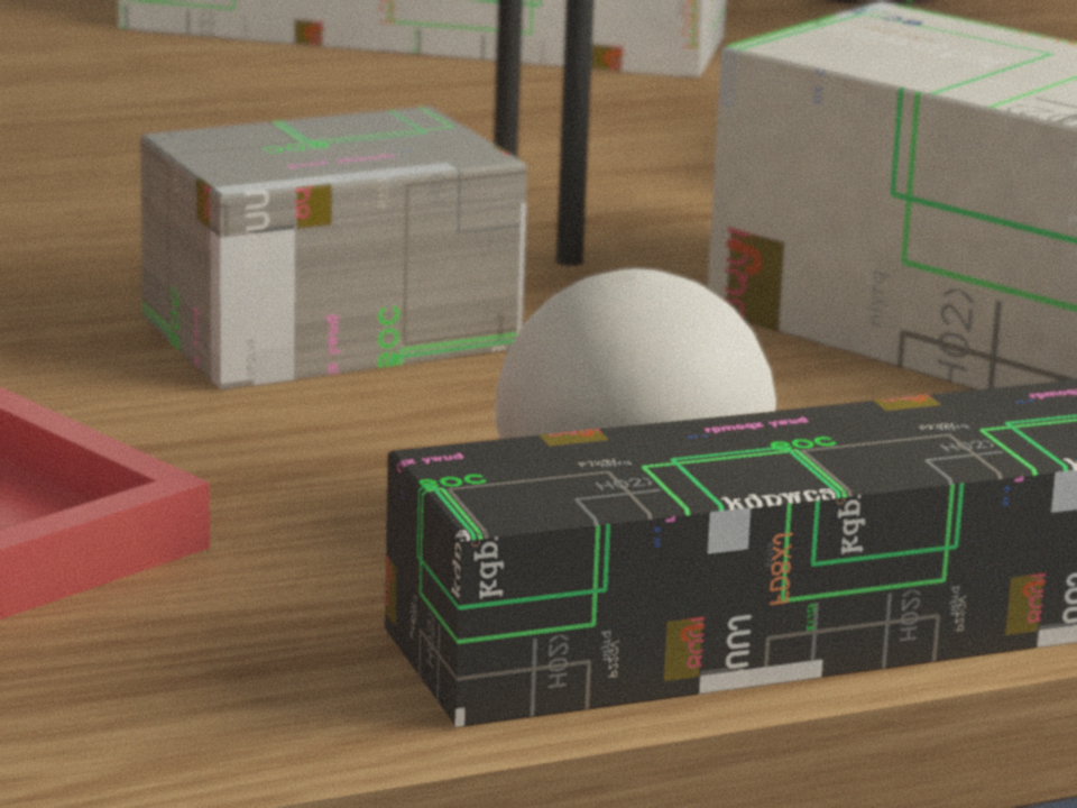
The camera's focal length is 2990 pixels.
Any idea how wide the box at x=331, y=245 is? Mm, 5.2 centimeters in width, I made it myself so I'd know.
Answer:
5.2 centimeters
